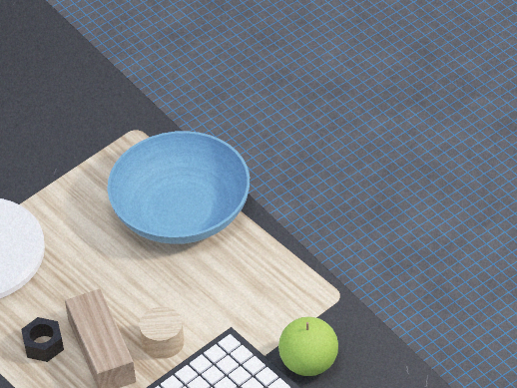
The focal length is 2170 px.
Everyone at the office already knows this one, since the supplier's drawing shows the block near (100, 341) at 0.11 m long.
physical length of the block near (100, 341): 0.11 m
